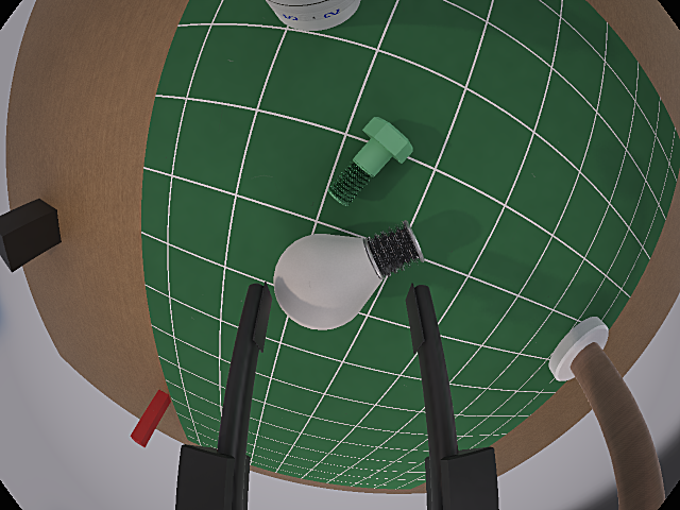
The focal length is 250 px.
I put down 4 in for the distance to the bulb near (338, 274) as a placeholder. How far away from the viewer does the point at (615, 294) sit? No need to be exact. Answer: 7 in
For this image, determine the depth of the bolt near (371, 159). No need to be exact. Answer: 5 in
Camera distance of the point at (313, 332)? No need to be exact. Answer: 8 in
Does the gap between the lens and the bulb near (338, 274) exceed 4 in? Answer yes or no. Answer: yes
